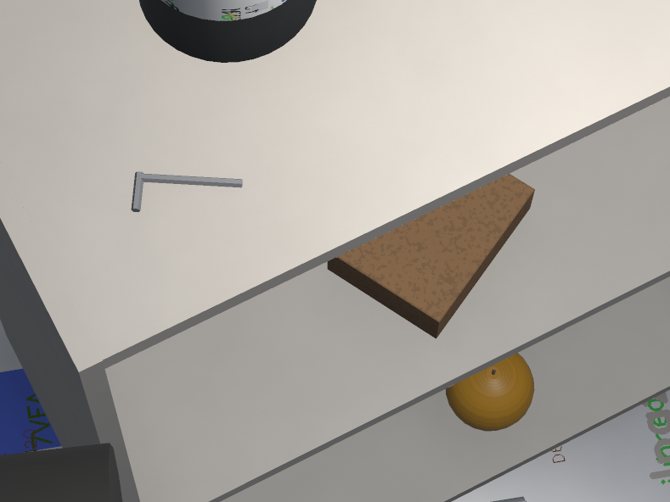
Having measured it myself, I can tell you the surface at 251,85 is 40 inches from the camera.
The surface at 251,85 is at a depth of 40 inches.
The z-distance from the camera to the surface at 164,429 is 50.2 inches.
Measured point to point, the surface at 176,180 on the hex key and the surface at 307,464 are 25.4 inches apart.
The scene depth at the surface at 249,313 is 51.5 inches.
